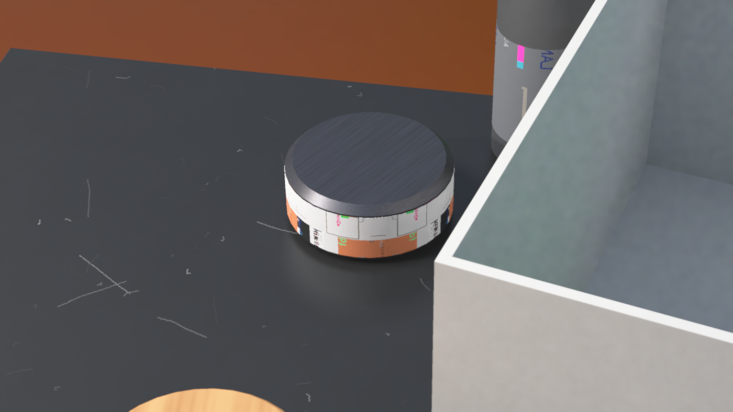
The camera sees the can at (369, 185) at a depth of 72.6 centimeters.
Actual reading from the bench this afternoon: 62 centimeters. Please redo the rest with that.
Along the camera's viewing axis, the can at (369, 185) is 62 centimeters out.
